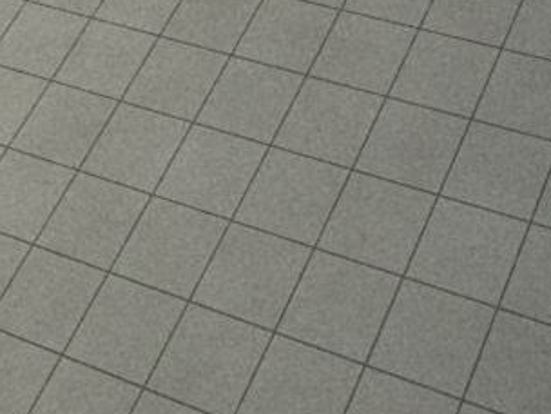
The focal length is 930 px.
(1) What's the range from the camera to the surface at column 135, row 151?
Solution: Roughly 47.8 cm.
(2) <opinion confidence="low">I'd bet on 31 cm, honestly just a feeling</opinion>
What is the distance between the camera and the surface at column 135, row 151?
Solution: 47.8 cm or so.
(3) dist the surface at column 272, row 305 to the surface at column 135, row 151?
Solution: Somewhere around 11.6 cm.
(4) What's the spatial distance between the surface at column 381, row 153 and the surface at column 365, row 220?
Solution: About 3.7 cm, straight-line.
